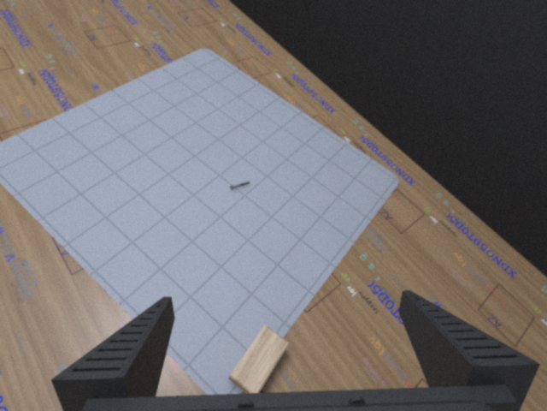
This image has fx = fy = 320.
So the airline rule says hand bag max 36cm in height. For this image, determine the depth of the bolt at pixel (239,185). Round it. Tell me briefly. Looks like 40cm.
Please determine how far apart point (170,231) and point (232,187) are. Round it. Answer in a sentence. I'd say 9cm.
